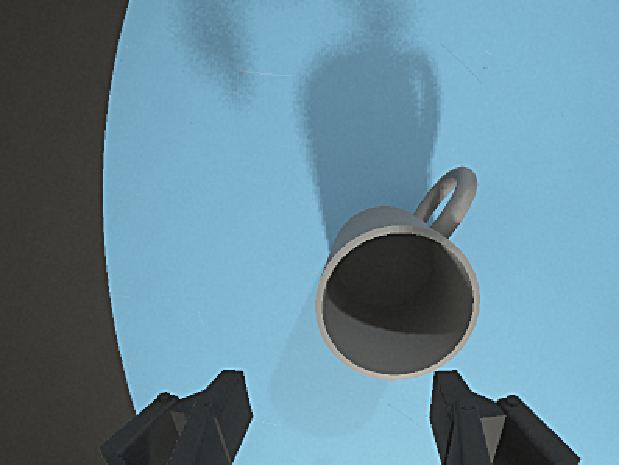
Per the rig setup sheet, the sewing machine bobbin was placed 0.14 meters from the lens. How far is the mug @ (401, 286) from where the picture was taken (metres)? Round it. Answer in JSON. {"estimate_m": 0.22}
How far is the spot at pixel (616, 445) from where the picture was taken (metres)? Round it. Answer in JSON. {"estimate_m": 0.21}
